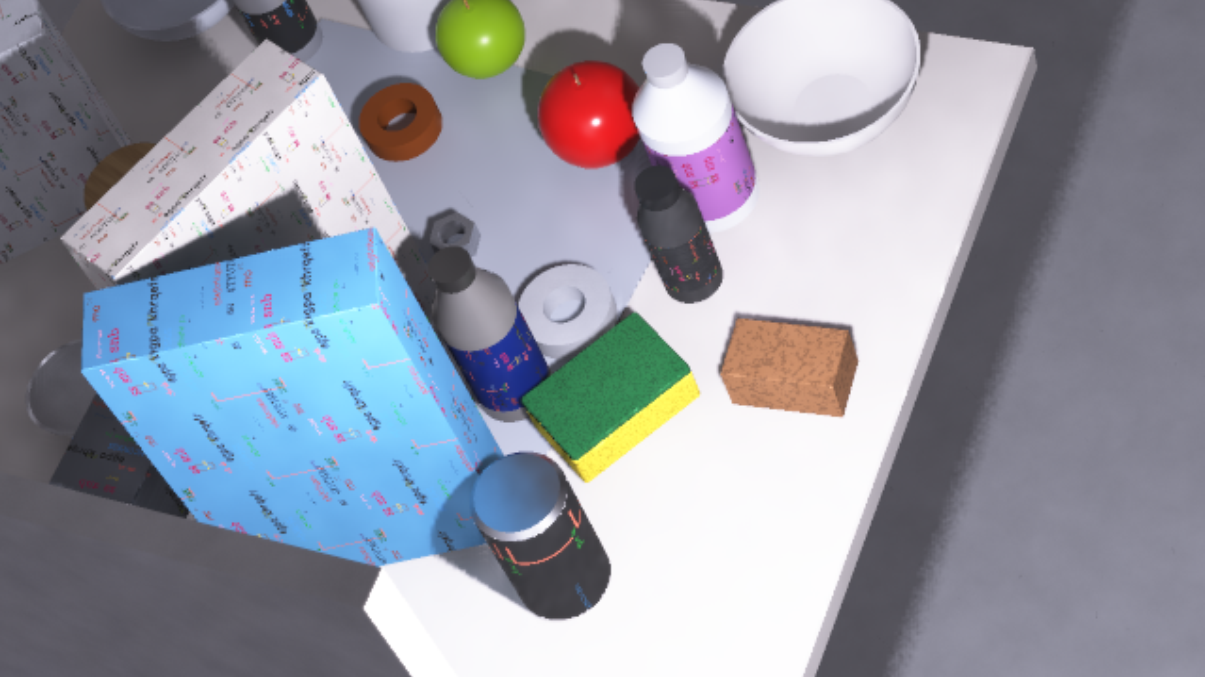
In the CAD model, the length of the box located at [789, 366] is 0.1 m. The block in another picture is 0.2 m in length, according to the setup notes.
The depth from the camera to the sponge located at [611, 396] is 2.1 m.
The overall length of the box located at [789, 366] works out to 0.1 m.
